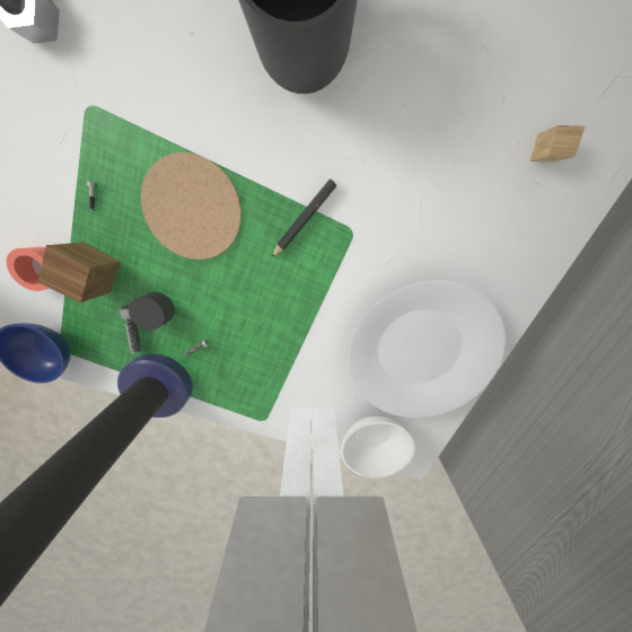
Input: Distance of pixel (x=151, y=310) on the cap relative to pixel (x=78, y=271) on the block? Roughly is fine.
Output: 3 inches
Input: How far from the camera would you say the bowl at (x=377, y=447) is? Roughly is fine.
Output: 15 inches
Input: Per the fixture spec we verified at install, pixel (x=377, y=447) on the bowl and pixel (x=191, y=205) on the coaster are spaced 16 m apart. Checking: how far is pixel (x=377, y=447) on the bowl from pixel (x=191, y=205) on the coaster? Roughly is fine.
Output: About 16 inches, going by the photo. Is 16 m a typo?
